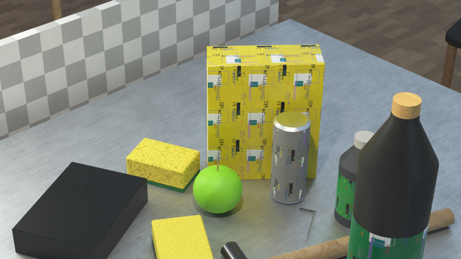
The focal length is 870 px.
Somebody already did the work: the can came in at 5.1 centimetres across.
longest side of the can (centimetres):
13.9
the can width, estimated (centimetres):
5.1
